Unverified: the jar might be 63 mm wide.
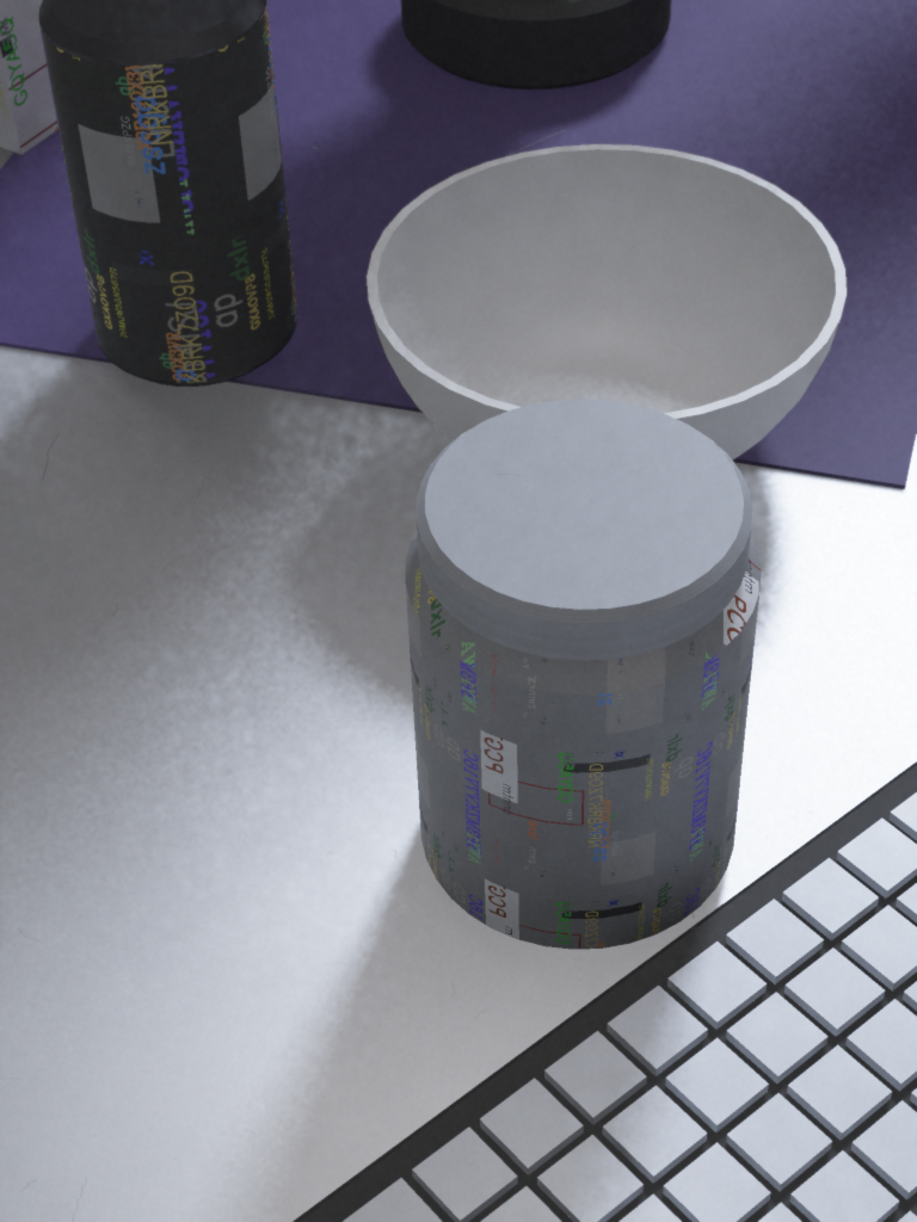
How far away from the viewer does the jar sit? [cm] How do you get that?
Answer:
True span ~ 7.6 cm
Edges: (411, 674), (750, 674)
Span in the image = 750 - 411 = 339 px
Focal length ~ 2110 px
Distance from the camera = focal length * true span / span in the image = 2110 * 7.6 / 339 = 47.3 cm
